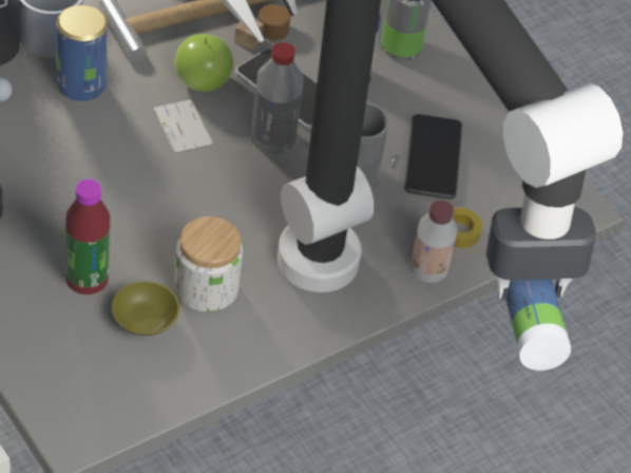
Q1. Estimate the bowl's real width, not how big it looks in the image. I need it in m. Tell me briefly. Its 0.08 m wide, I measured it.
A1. The stated value is 0.08 m.

